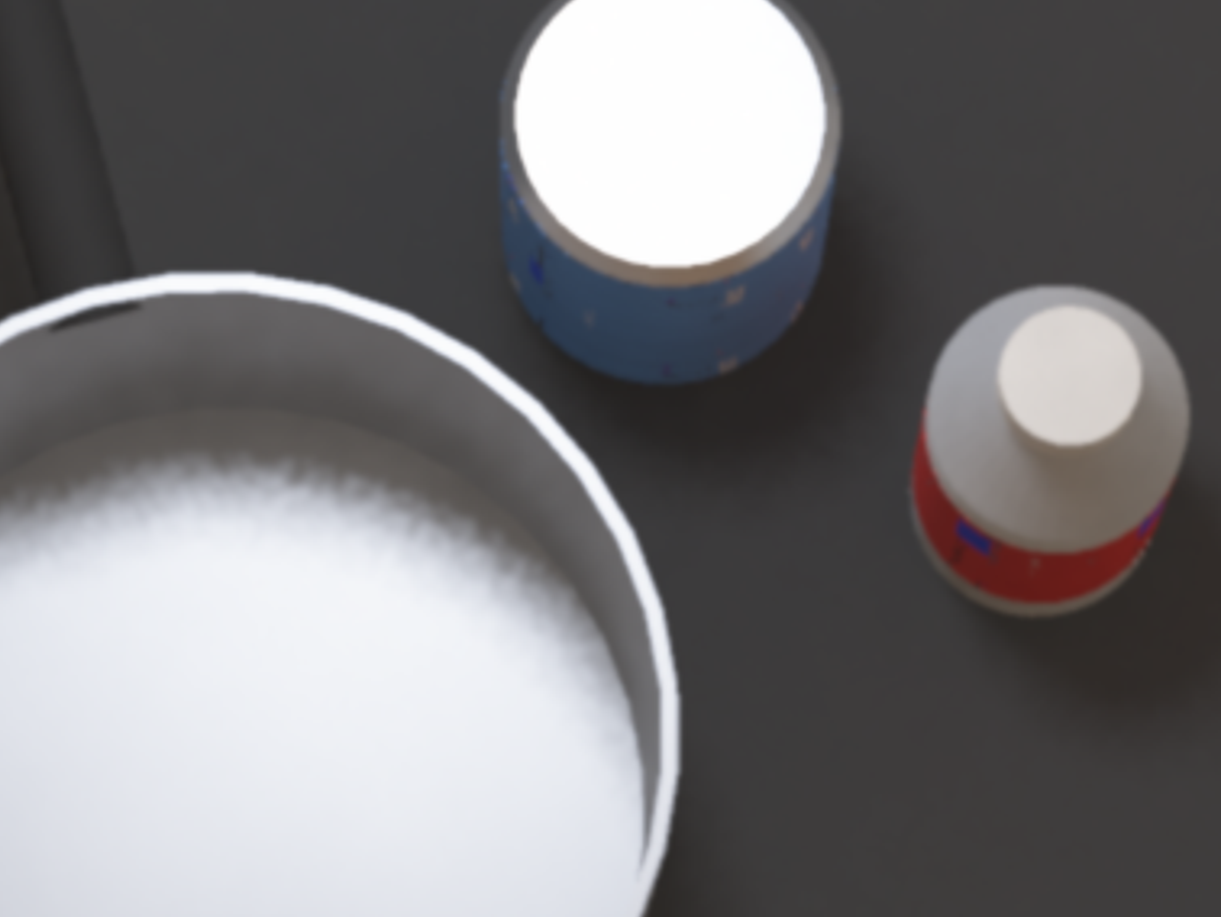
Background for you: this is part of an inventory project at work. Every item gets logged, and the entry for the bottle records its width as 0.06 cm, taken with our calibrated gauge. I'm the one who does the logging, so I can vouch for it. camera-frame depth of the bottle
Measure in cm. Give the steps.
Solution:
0.06 cm can't be right, so I'll go by the picture.
Actual span ≈ 5.5 cm
Edge pixels: (925, 416), (1171, 486)
Span in the image = √((1171 − 925)² + (486 − 416)²) = 256 px
Focal length ≈ 8020 px
Distance = focal length × actual span / span in the image = 8020 × 5.5 / 256 = 172.3 cm
